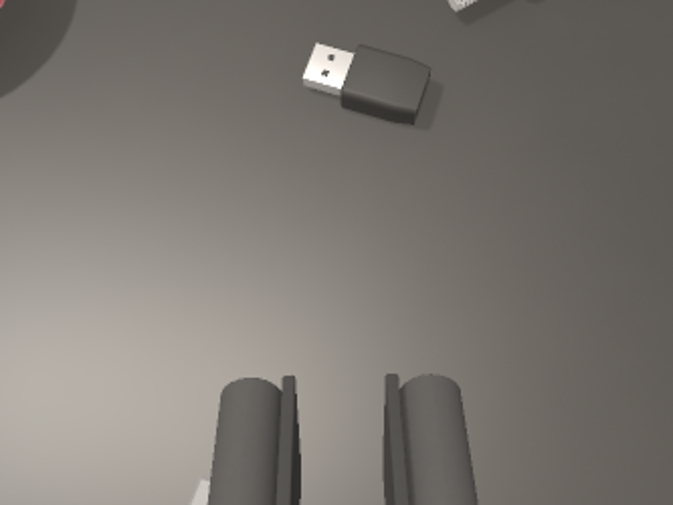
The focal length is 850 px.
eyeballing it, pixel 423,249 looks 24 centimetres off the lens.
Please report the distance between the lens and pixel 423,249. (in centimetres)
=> 22.9 centimetres.
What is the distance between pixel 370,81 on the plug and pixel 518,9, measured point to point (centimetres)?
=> 5.5 centimetres.
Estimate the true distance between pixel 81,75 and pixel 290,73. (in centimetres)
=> 6.1 centimetres.
